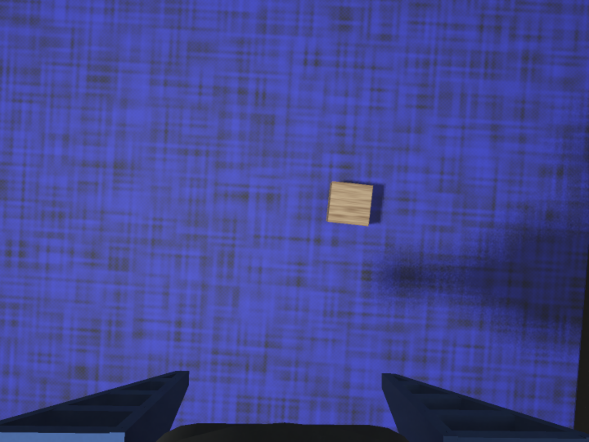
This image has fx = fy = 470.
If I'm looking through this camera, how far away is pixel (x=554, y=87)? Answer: 36.7 cm.
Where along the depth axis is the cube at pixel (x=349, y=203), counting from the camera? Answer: 34.3 cm.
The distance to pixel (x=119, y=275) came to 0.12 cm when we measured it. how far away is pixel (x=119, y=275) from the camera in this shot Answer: That 0.12 cm doesn't fit this picture. I'd estimate 37.9 cm.
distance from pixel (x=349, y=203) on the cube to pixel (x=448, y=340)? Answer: 14 cm.
